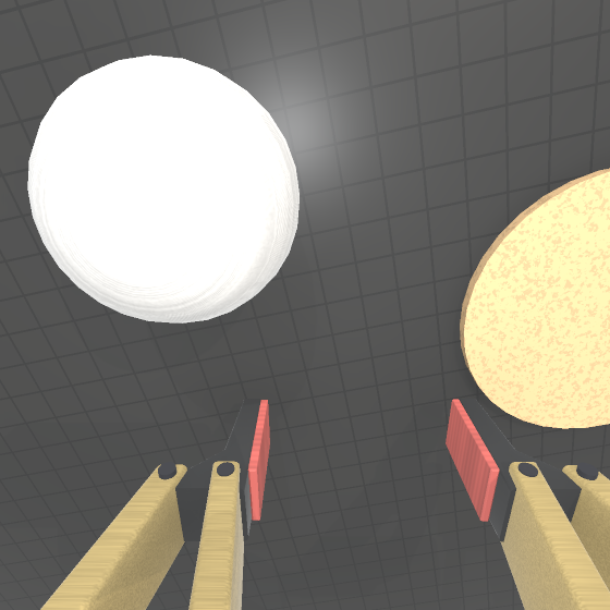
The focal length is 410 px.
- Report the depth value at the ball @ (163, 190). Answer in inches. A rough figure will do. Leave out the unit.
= 3
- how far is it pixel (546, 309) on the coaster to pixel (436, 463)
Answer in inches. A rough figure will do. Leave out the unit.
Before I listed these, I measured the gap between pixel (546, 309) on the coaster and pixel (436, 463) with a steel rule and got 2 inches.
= 2
